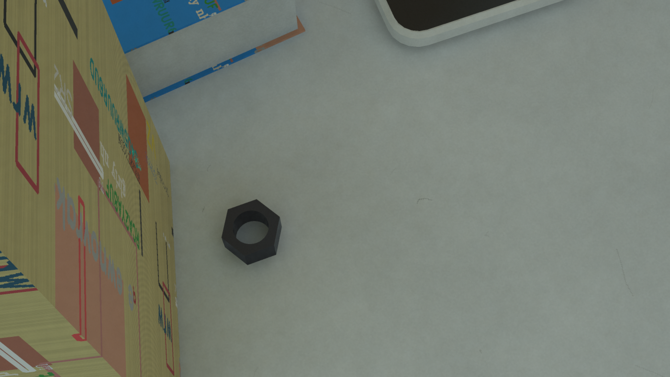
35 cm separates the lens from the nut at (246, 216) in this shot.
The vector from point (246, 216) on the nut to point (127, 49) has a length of 7.1 cm.
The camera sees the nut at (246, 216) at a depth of 35 cm.
